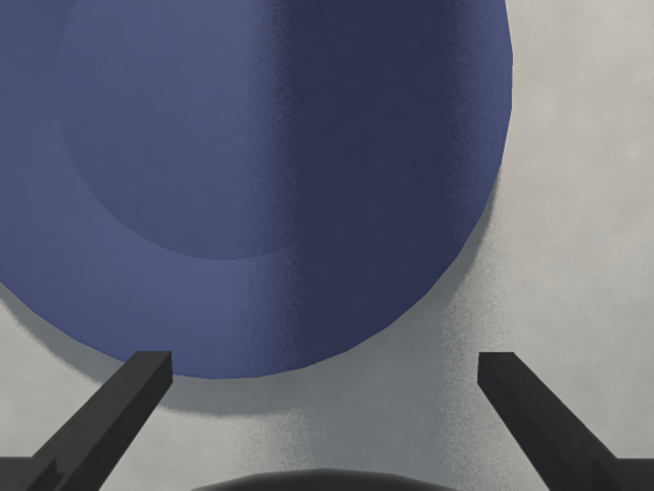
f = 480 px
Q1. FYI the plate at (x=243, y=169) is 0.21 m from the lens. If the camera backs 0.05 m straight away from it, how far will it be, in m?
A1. 0.26 m

